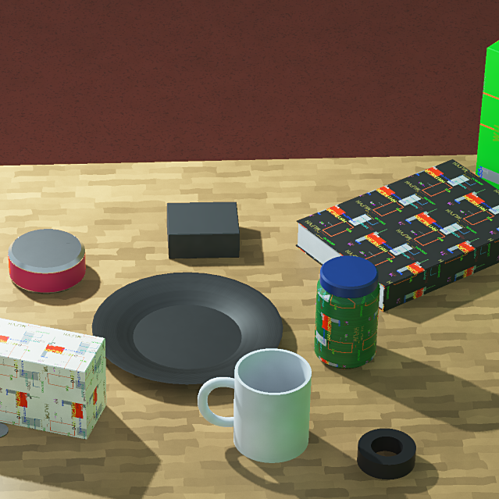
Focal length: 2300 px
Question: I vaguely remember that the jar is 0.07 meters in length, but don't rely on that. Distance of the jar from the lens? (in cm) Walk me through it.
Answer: Physical size ≈ 11.9 cm
Edge pixels: (343, 368), (350, 255)
Apparent size = √((350 - 343)² + (368 - 255)²) = 113 px
Depth = focal length · physical size / apparent size = 2300 · 11.9 / 113 = 242.2 cm
